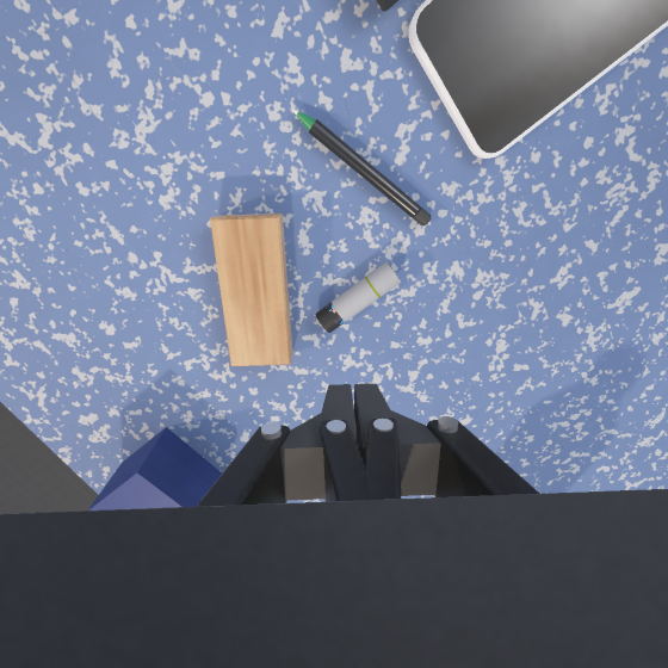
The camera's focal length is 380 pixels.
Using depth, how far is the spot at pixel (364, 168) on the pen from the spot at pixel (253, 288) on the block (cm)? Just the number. 8.3
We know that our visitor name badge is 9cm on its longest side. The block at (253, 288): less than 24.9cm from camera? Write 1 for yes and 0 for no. 1
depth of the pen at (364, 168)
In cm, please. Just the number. 18.8
